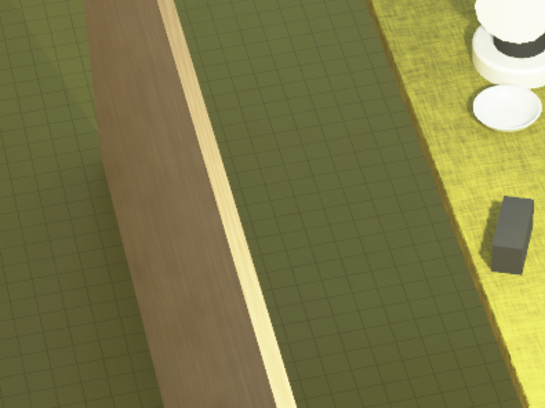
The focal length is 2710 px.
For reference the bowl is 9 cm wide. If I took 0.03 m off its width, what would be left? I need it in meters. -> That comes to 0.06 m.
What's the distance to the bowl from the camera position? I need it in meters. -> The camera is 3.62 m from the bowl.
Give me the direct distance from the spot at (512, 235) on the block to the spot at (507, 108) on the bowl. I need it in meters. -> I get 0.29 m.
